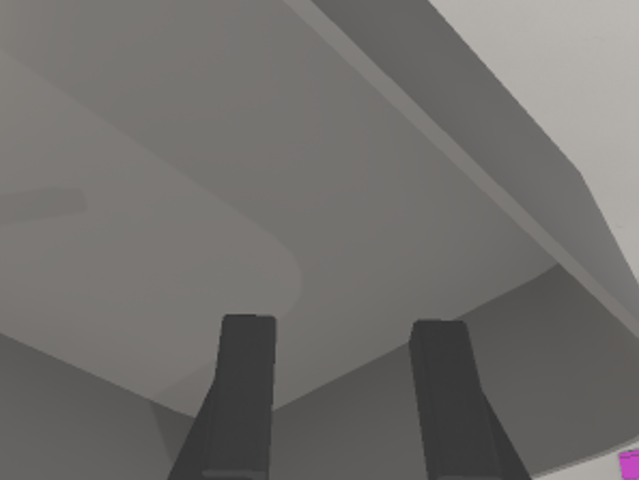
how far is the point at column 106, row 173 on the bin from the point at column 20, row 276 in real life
0.06 m
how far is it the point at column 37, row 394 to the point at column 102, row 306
0.04 m
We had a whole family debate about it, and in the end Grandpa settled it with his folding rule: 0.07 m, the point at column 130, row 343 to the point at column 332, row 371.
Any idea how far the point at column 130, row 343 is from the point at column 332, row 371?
0.07 m
